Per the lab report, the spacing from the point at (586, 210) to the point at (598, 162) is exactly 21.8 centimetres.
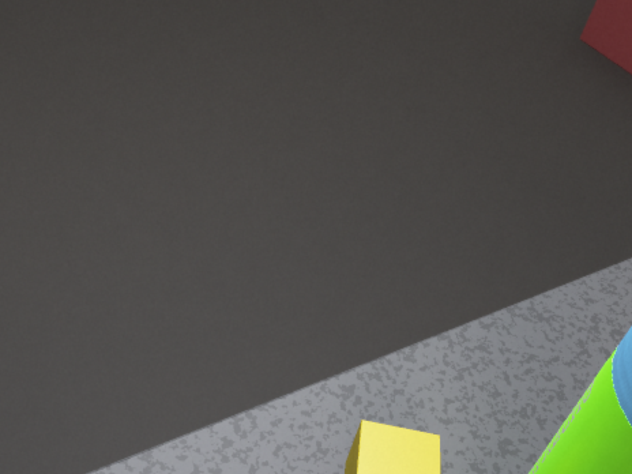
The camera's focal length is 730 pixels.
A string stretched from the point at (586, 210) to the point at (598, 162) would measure 21.8 centimetres.
